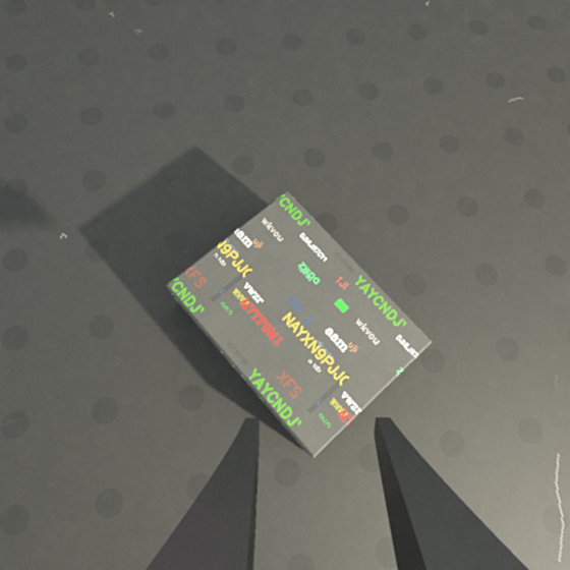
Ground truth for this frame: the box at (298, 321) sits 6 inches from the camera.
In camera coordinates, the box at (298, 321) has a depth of 6 inches.
